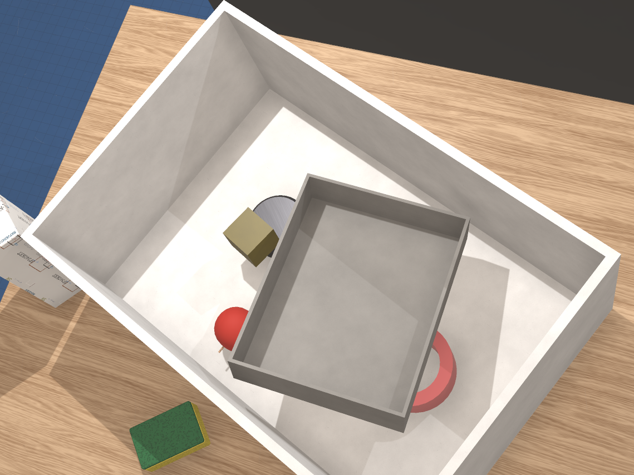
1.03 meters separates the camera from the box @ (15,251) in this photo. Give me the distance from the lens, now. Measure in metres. Depth: 1.03 meters.
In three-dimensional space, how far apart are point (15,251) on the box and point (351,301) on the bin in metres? 0.35 meters
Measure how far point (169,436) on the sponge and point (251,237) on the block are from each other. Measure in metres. 0.23 meters
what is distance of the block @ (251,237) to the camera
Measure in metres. Depth: 1.06 meters.
